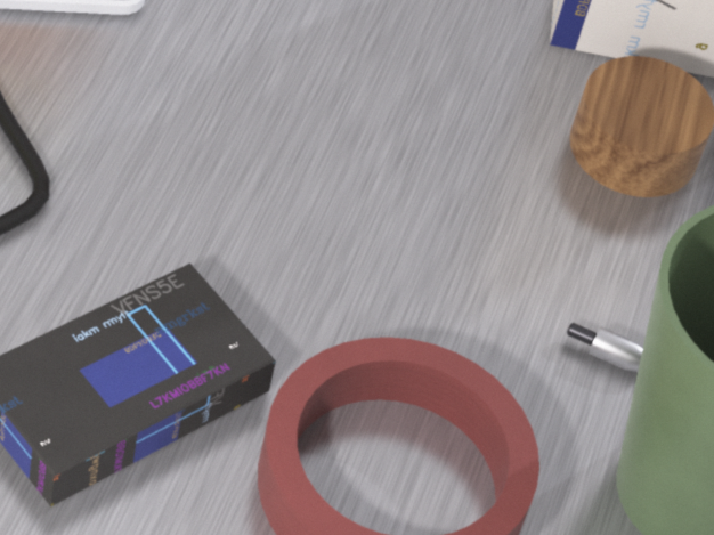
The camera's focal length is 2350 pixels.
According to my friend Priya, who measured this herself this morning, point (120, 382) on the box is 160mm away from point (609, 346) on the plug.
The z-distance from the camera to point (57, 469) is 678mm.
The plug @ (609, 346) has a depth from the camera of 753mm.
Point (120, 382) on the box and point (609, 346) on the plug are 160mm apart.
